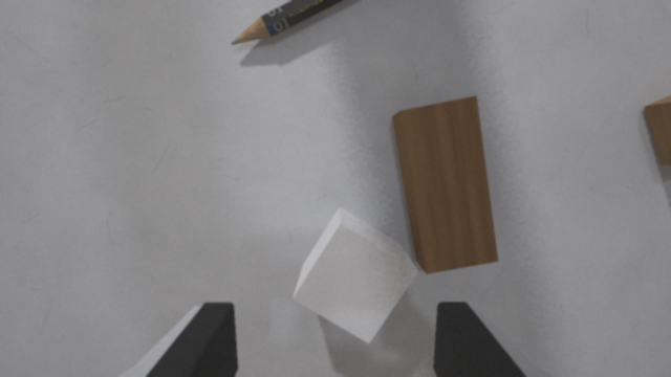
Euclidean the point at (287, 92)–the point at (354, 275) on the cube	8.3 cm
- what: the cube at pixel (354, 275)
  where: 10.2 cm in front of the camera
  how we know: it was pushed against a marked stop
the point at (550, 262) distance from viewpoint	13.5 cm
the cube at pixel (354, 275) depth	10.2 cm
